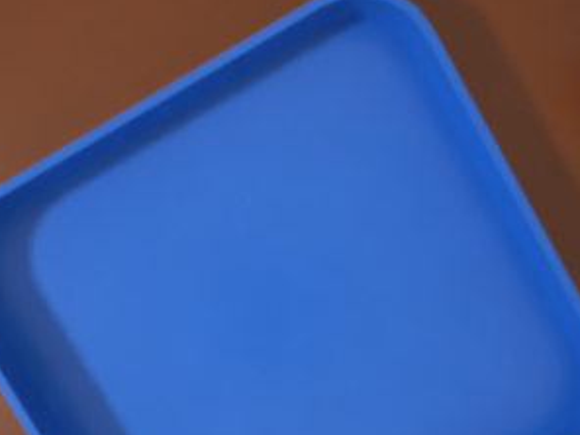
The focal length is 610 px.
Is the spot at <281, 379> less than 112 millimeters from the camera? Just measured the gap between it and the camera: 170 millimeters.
No.

